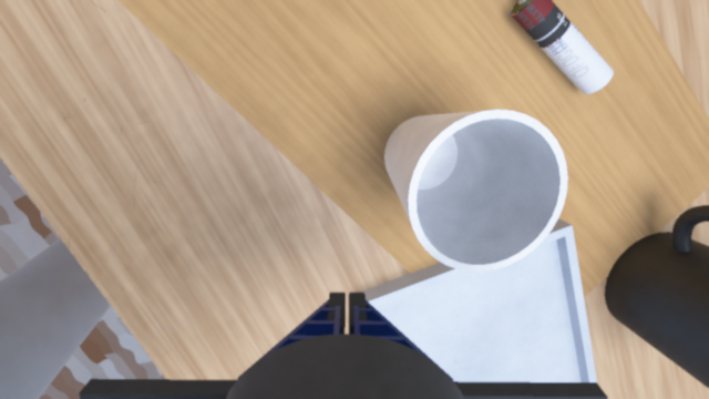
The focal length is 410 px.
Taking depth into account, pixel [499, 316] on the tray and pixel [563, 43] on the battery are 174 mm apart.
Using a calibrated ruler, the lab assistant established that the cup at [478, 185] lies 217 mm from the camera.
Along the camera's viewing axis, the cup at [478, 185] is 217 mm out.
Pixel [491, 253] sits 176 mm from the camera.
